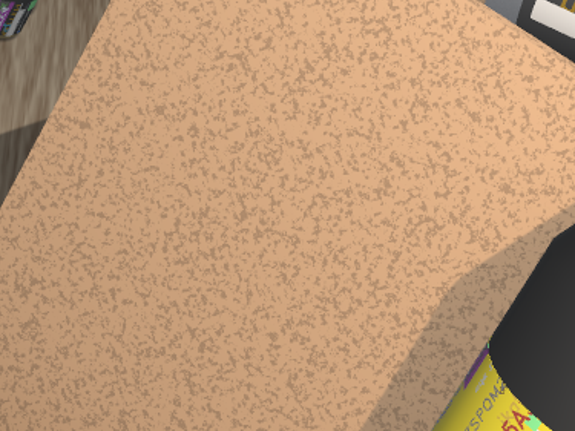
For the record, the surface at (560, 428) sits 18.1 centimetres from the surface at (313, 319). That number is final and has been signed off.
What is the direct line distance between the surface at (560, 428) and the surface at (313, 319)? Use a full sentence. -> A string stretched from the surface at (560, 428) to the surface at (313, 319) would measure 18.1 centimetres.
